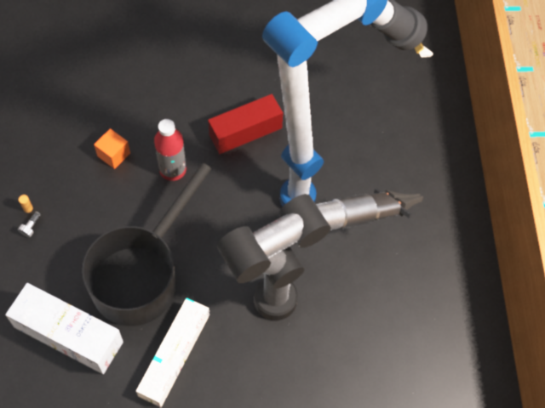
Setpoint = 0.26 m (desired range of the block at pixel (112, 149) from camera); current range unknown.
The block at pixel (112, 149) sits 1.87 m from the camera.
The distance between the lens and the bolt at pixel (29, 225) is 1.82 m.
